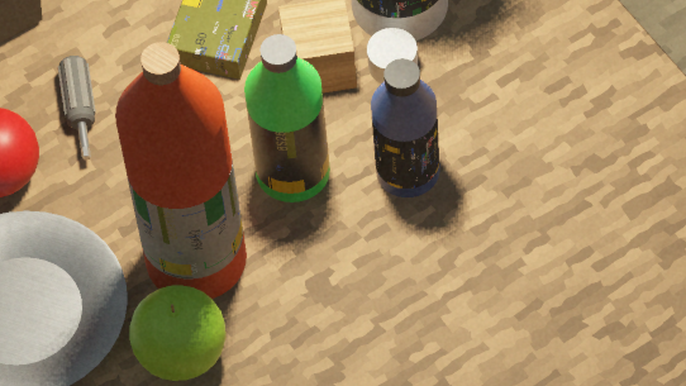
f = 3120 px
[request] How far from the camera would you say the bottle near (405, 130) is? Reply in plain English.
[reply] Maybe 2.64 m.
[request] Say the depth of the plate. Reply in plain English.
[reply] Depth: 2.69 m.
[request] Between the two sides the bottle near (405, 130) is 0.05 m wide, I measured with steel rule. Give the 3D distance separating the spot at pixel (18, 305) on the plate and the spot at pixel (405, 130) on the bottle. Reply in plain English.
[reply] 0.33 m
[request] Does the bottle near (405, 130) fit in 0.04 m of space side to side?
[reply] No.
